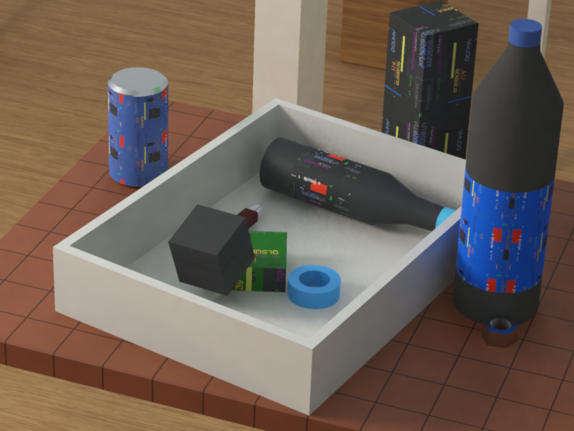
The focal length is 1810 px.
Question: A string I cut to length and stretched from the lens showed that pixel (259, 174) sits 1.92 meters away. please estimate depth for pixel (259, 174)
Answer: It's 1.92 meters, as stated.

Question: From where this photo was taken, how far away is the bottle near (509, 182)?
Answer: 1.61 meters.

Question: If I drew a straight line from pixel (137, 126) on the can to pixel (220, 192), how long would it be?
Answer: It comes to 0.11 meters.

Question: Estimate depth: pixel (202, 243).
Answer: The camera is 1.66 meters from pixel (202, 243).

